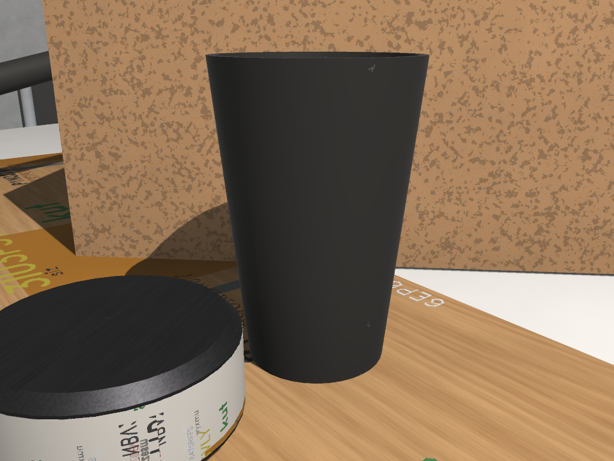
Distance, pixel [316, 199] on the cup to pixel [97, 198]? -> Approximately 18.6 cm
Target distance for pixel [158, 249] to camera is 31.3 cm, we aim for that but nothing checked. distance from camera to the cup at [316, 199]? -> Approximately 18.5 cm
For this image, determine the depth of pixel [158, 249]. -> Approximately 33.3 cm
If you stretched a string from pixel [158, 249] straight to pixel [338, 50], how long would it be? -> Approximately 14.7 cm
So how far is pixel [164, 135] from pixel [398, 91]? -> Approximately 16.8 cm
